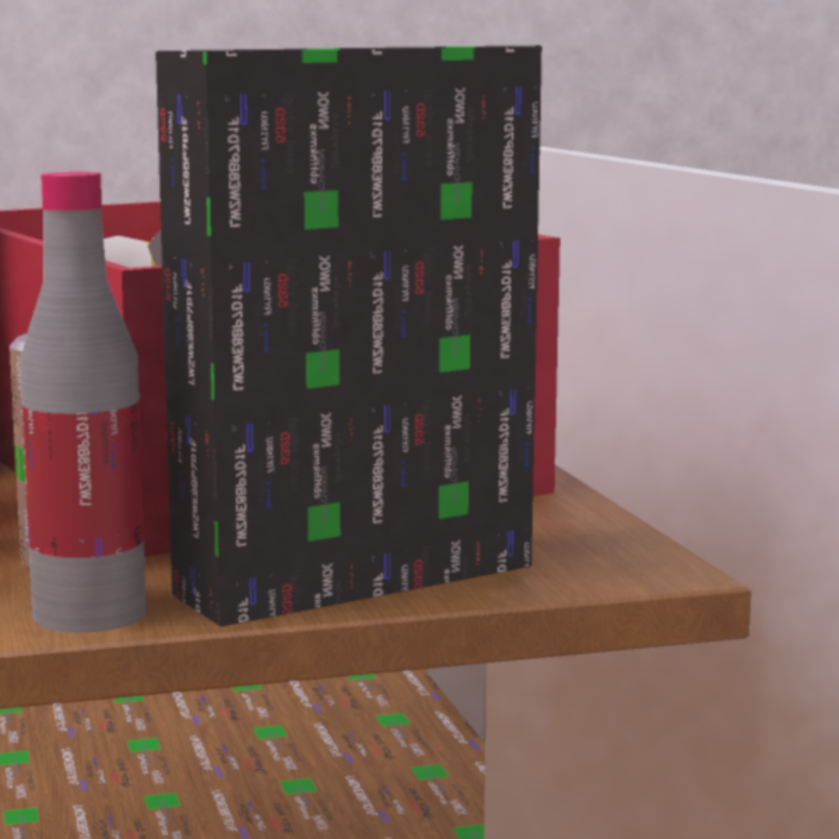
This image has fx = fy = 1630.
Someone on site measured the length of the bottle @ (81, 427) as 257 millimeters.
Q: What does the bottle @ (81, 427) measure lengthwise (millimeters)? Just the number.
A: 257
